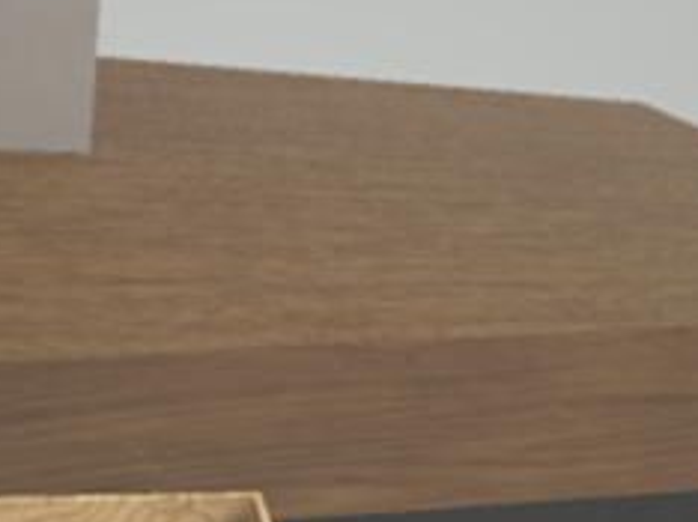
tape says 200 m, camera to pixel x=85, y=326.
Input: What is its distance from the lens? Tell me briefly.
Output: I think there's been a mix-up: it looks like 203 centimeters, not 200 m.
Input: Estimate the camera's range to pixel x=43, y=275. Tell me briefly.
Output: I'd estimate 222 centimeters.
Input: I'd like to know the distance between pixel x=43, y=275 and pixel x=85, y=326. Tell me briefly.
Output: Roughly 27 centimeters.
